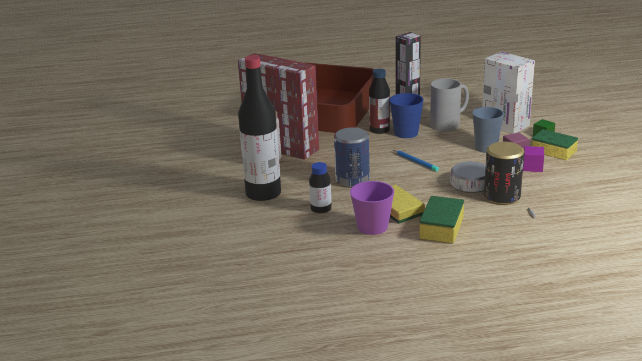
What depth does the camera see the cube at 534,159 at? about 183 cm
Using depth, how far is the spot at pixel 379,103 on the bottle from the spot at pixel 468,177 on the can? about 35 cm
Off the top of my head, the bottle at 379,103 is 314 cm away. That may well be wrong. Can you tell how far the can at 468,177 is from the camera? about 176 cm
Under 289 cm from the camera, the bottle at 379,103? yes
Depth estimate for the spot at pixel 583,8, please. about 286 cm
